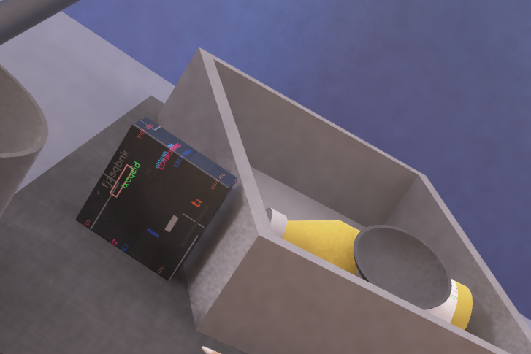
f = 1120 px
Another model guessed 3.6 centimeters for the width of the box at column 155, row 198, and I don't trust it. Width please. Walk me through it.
Distance from the camera ≈ 72.1 cm
Opposite edges: (107, 166), (205, 230)
Size in pixels = √((205 − 107)² + (230 − 166)²) = 117 px
Real size = distance from the camera × size in pixels ÷ focal length = 72.1 × 117 ÷ 1120 = 7.5 cm
